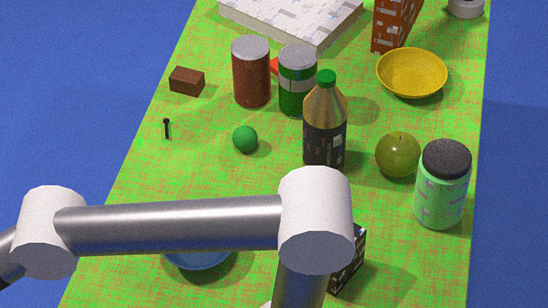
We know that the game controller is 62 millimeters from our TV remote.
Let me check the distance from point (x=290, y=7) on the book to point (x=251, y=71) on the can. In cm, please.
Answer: 26 cm.
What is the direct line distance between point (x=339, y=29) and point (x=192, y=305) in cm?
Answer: 64 cm.
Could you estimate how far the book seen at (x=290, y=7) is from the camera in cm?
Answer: 167 cm.
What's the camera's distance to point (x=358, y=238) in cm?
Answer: 124 cm.
